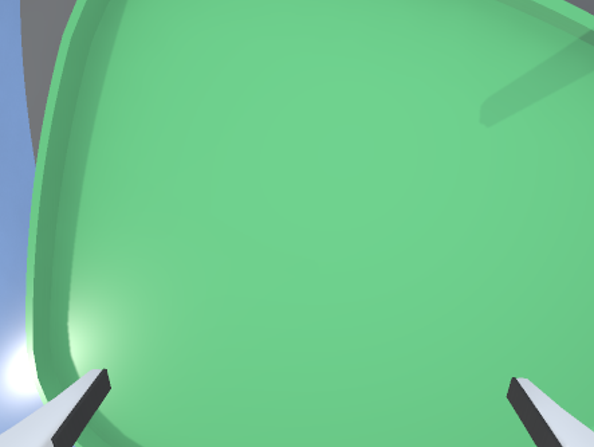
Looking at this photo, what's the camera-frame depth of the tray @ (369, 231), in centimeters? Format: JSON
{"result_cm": 15}
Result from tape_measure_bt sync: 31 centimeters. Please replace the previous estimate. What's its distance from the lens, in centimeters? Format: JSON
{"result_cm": 31}
